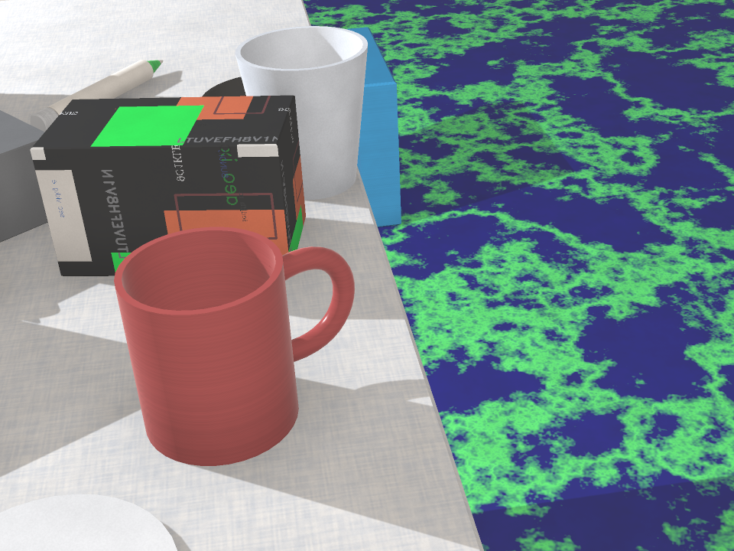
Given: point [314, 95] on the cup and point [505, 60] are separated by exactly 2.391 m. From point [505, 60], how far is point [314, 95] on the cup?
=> 2.391 m
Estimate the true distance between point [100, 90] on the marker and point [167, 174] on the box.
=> about 0.275 m
